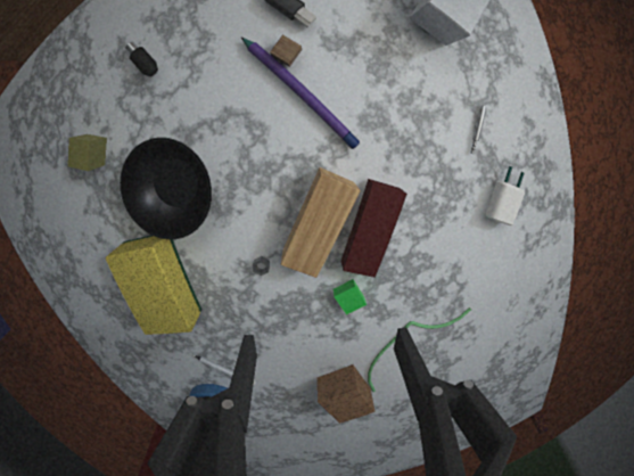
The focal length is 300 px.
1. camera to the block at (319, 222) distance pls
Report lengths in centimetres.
24.5
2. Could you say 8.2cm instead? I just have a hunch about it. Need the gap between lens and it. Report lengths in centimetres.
24.5
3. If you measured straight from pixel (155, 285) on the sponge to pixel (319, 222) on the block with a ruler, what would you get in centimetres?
17
